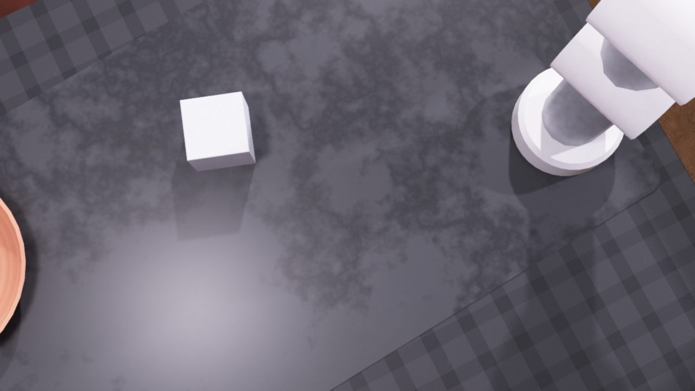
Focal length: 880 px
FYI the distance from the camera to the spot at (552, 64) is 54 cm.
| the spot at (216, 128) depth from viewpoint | 65.3 cm |
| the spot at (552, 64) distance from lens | 54 cm |
